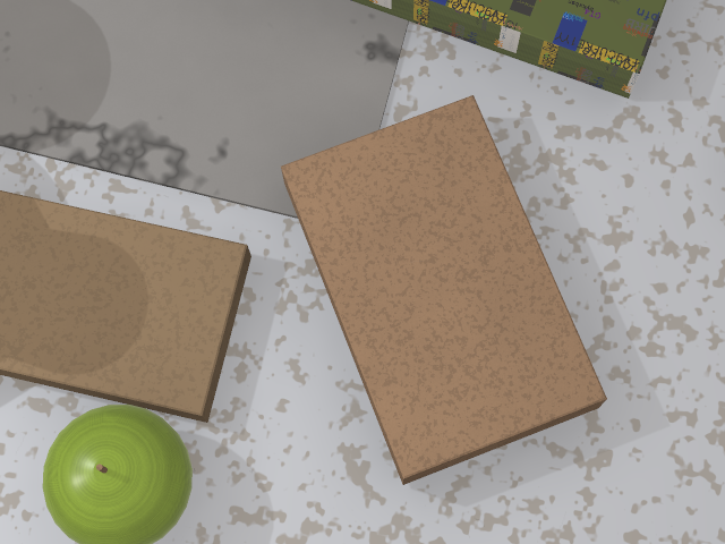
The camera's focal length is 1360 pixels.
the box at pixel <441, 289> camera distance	59 centimetres
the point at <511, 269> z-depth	59.2 centimetres
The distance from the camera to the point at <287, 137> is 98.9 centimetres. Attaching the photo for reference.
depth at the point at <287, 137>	98.9 centimetres
